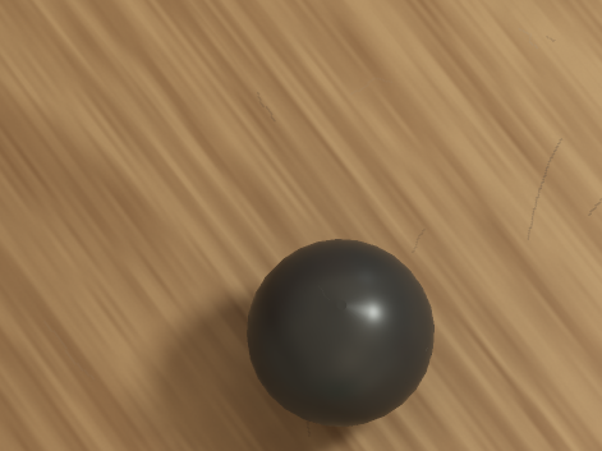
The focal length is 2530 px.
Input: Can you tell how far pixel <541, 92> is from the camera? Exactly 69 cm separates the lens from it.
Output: 69 cm.
